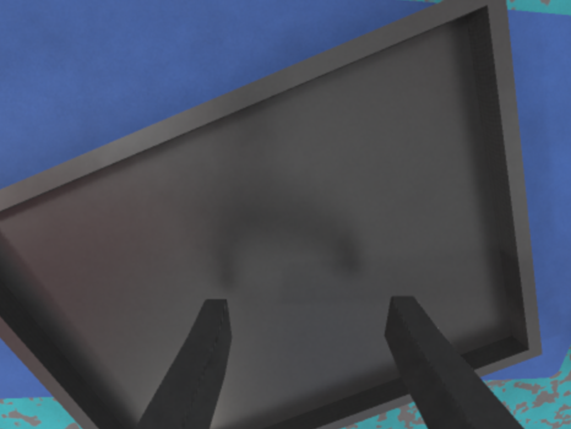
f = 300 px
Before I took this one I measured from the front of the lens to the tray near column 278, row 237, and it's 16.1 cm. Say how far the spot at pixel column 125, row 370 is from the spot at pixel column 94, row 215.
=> 10 cm.
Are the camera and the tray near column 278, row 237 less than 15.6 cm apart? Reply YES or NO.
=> NO.
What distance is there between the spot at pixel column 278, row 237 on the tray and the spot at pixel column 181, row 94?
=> 8.5 cm.
